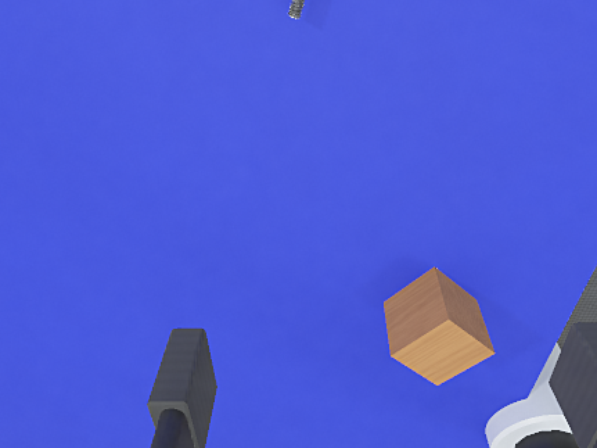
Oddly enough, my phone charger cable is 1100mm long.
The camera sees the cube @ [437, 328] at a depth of 279mm.
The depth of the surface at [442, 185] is 274mm.
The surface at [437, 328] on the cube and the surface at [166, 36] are 211mm apart.
